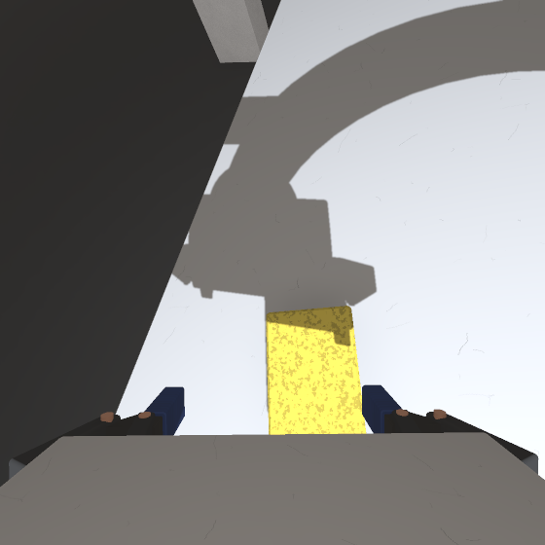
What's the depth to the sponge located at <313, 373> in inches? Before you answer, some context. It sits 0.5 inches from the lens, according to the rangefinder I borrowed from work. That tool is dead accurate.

It looks closer to 8.6 inches, so I'd double-check that 0.5 inches.

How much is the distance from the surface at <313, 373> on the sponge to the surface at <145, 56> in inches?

80.5 inches

